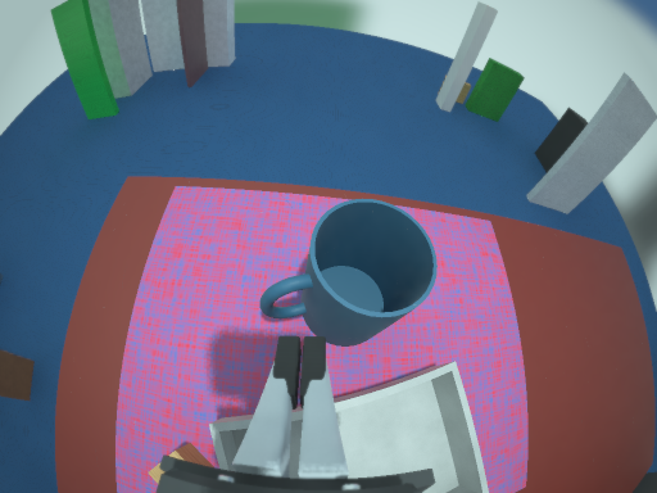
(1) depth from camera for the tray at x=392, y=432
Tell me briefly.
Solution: Looks like 0.202 m.
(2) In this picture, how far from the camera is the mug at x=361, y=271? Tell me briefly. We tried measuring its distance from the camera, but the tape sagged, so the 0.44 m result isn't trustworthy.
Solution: Maybe 0.281 m.
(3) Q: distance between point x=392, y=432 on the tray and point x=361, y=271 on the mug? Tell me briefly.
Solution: Just about 0.167 m.
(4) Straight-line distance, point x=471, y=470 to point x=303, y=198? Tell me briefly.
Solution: I'd say 0.35 m.
